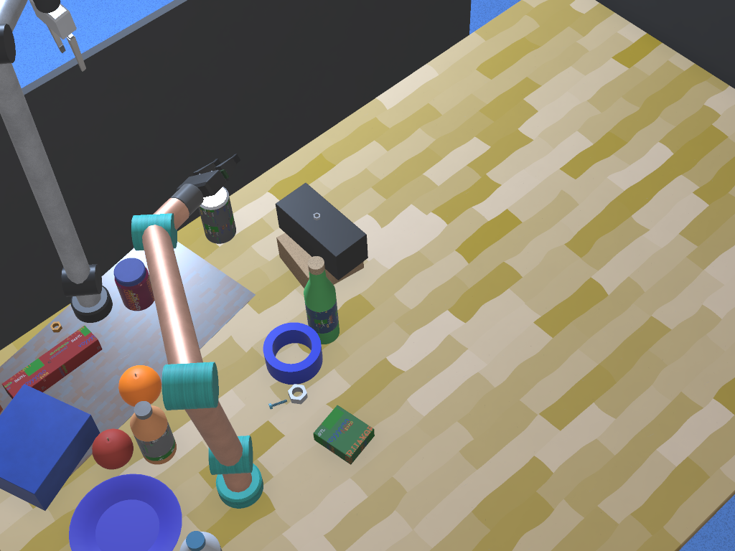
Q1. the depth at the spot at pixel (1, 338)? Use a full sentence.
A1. The camera sees the spot at pixel (1, 338) at a depth of 264 centimeters.

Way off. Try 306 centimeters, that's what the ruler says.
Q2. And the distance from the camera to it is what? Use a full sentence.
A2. The depth of the spot at pixel (1, 338) is 306 centimeters.

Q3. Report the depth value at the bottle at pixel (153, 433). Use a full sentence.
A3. The scene depth at the bottle at pixel (153, 433) is 224 centimeters.

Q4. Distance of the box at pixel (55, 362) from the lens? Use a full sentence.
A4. The z-distance from the camera to the box at pixel (55, 362) is 245 centimeters.

